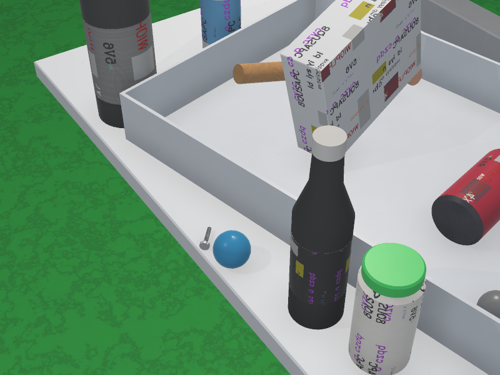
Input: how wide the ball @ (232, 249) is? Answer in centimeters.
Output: about 4.1 centimetres
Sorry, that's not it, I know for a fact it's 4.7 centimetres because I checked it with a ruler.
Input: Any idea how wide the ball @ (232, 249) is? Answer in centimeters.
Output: 4.7 centimetres
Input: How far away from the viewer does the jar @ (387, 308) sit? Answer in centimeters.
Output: about 76.2 centimetres
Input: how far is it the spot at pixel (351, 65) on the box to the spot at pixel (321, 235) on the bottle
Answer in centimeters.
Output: about 30.3 centimetres
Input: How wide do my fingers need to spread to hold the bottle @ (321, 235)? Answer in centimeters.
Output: about 6.6 centimetres
